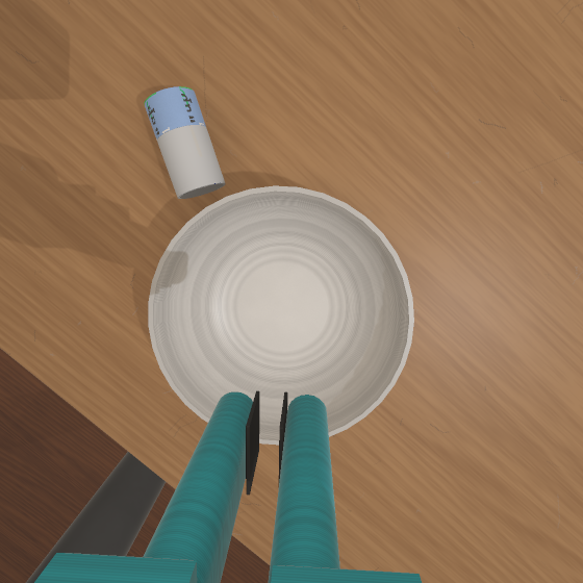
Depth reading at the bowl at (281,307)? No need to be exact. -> 28 cm, roughly.
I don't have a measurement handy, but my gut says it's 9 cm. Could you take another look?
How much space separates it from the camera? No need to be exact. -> About 28 cm from the camera.
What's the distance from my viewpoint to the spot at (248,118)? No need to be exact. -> The spot at (248,118) sits about 26 cm away.
